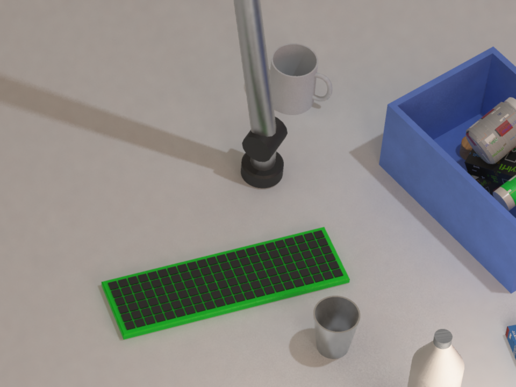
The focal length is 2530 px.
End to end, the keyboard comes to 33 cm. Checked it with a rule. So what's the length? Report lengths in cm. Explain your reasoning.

Real size ≈ 33.0 cm (as stated)
So the length is 33.0 cm.
